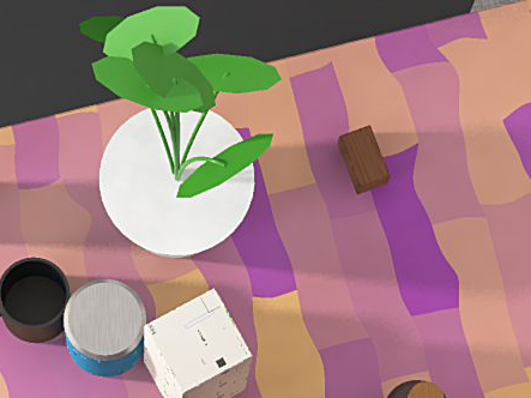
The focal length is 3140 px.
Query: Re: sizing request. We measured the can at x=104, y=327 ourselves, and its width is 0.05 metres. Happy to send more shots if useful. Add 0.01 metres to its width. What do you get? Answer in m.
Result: 0.06 metres
